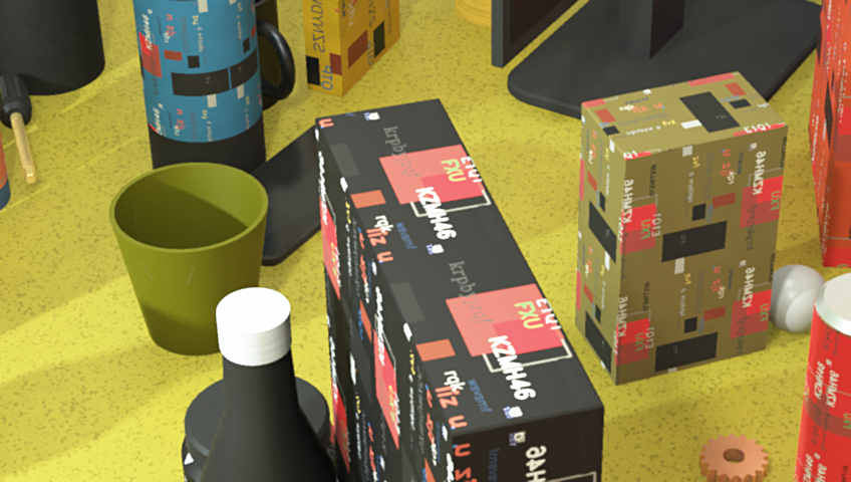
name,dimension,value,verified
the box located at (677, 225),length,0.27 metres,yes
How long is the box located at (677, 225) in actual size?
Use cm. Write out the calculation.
Physical span = 27.0 cm (given)
No estimate is needed, so the answer is 27.0 cm.
